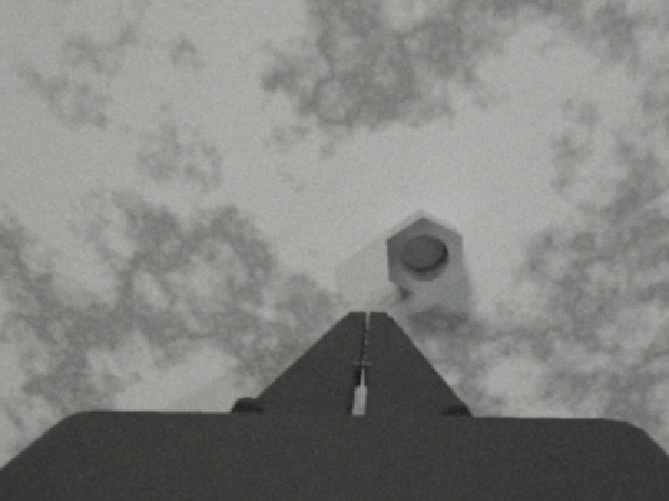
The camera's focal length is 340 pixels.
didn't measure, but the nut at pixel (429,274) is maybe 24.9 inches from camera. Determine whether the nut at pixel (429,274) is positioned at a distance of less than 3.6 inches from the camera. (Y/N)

N

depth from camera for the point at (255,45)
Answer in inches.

4.5

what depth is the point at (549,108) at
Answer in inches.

4

